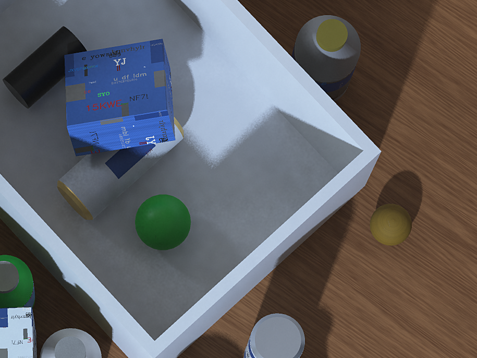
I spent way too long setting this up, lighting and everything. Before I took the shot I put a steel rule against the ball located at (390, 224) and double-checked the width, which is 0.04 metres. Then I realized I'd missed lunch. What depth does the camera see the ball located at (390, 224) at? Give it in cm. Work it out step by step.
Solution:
True span = 4.0 cm (from the question)
Endpoints: (372, 215), (409, 234)
Span in the image = √((409 − 372)² + (234 − 215)²) = 42 px
Focal length ≈ 2760 px
Distance from the camera = focal length × true span / span in the image = 2760 × 4.0 / 42 = 262.9 cm
